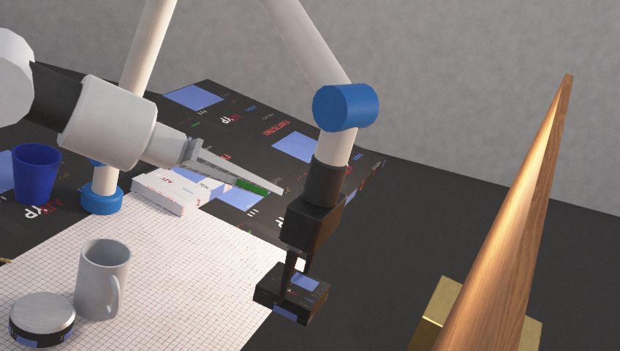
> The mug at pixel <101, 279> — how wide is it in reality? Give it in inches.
Roughly 2.8 inches.
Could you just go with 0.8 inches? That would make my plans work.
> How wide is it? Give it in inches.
Roughly 2.8 inches.
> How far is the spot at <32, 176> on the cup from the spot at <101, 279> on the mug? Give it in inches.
Roughly 12.1 inches.
